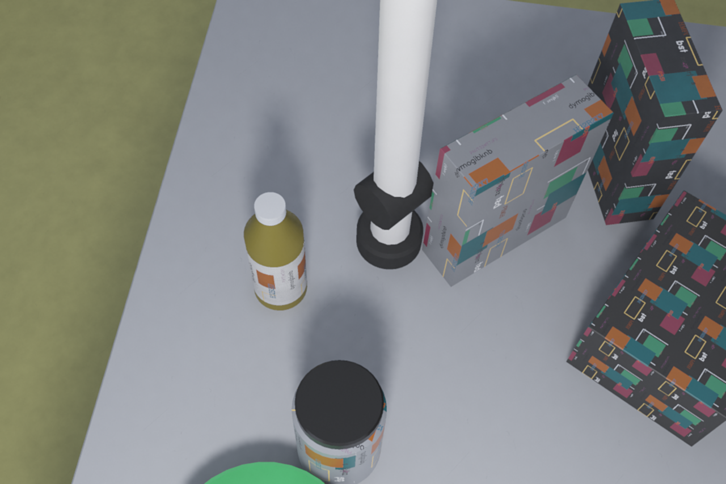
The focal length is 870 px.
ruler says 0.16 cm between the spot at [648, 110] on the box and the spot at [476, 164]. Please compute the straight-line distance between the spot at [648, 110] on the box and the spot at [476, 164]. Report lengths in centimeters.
About 20.3 cm, going by the photo. Is 0.16 cm a typo?
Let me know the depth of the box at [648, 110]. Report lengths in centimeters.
Around 89 cm
